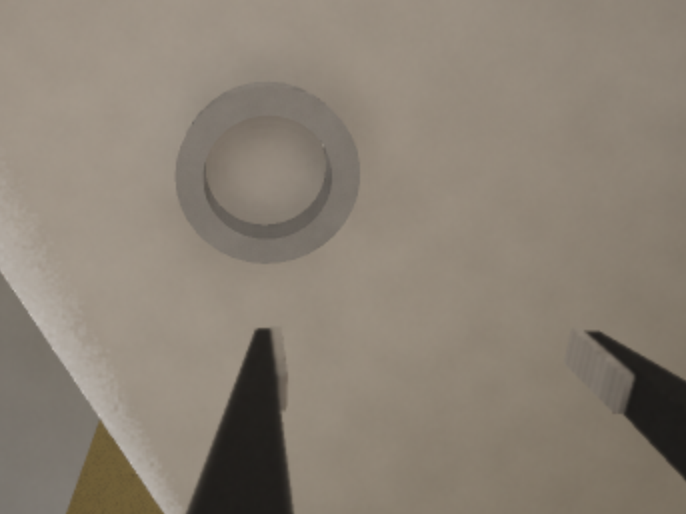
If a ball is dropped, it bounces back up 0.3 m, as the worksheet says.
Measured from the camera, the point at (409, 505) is 0.46 m away.
